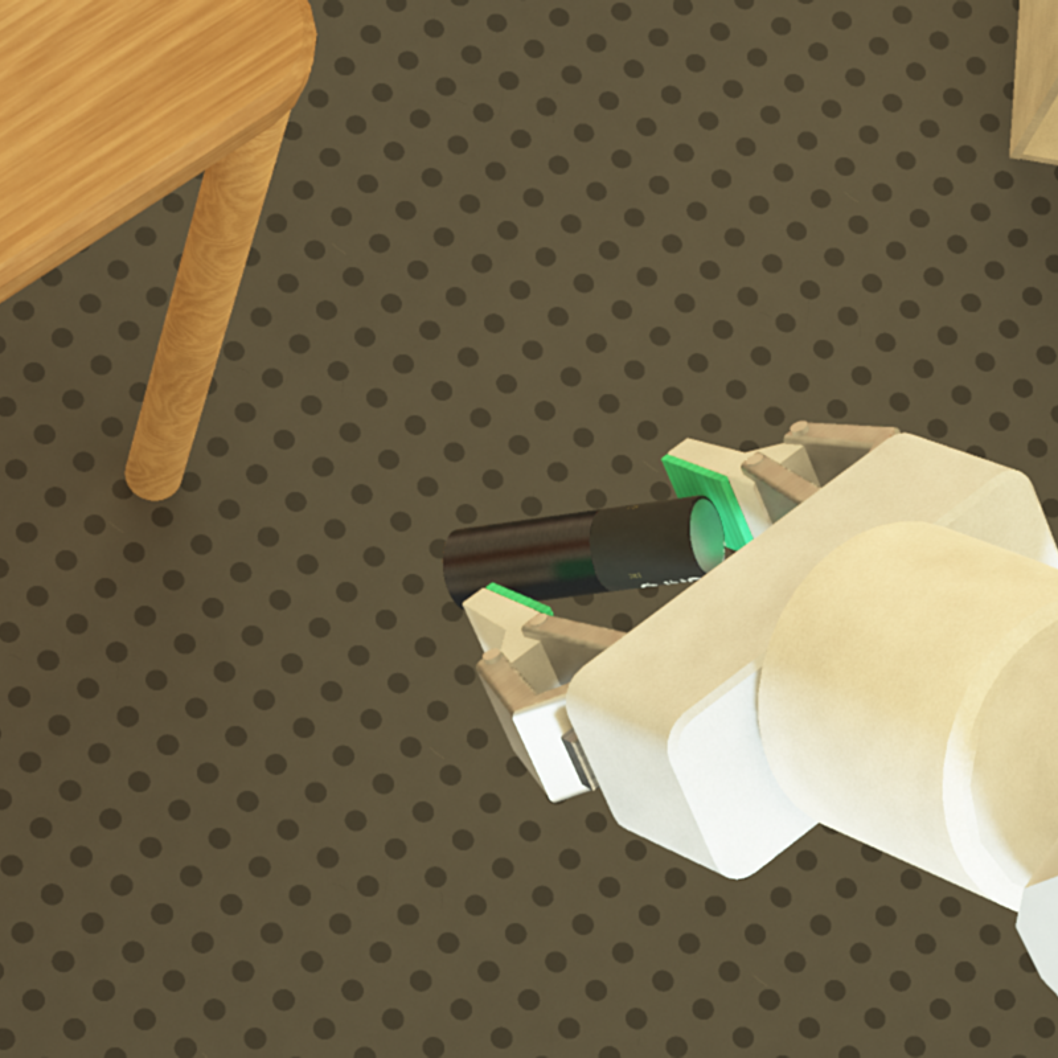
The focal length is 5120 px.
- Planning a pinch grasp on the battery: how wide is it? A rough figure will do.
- Approx. 2 cm.
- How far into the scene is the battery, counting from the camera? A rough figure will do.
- Approx. 128 cm.
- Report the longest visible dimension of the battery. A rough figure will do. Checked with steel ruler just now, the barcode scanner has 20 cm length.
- Approx. 7 cm.
